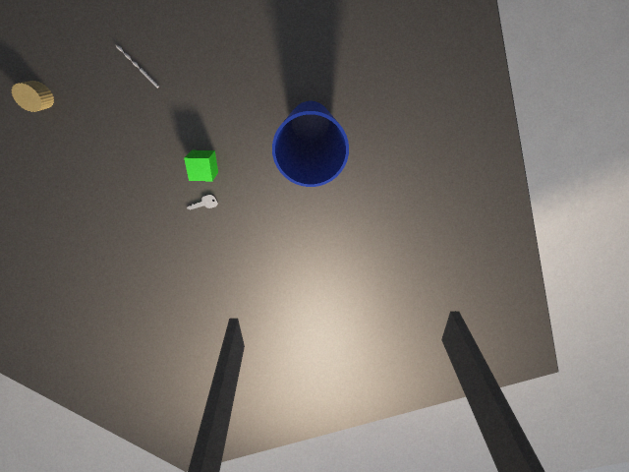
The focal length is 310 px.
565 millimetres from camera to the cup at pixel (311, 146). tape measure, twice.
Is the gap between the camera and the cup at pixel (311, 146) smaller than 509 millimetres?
nope
